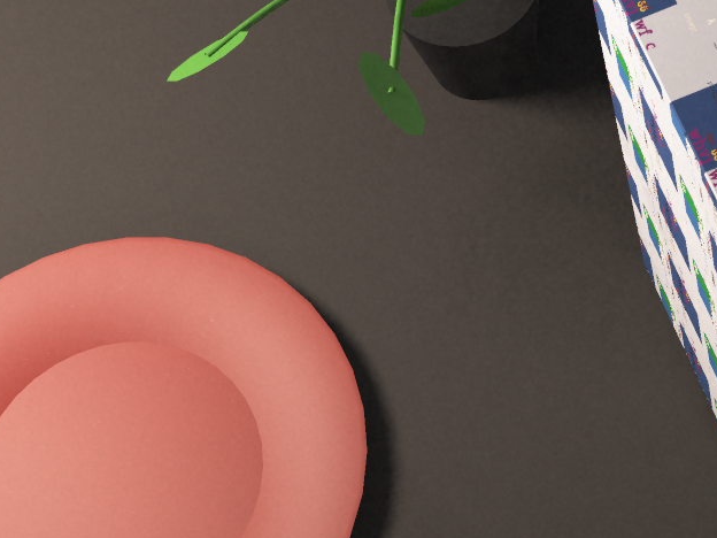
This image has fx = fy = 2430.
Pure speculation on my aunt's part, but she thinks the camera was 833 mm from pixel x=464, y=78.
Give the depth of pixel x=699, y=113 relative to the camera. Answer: Roughly 905 mm
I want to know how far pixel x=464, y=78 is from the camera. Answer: Roughly 1256 mm
